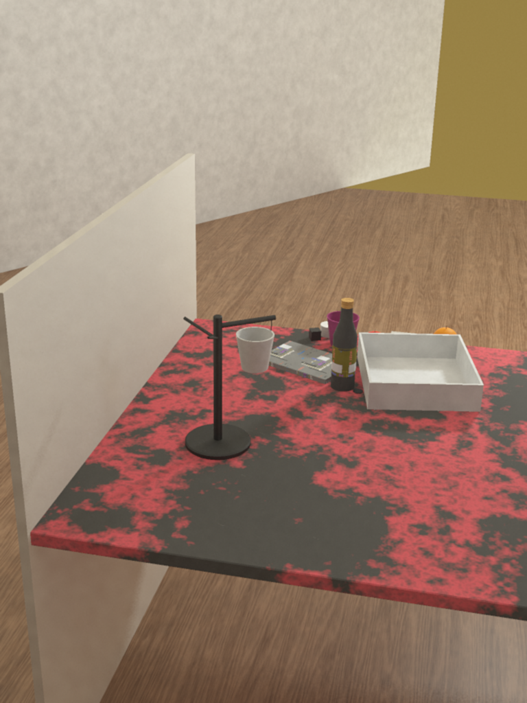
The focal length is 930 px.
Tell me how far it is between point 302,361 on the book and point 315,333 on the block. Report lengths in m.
approximately 0.17 meters
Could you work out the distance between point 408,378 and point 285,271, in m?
approximately 2.83 meters
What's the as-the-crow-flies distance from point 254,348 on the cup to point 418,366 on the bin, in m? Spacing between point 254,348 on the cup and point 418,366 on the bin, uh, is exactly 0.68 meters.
0.68 meters
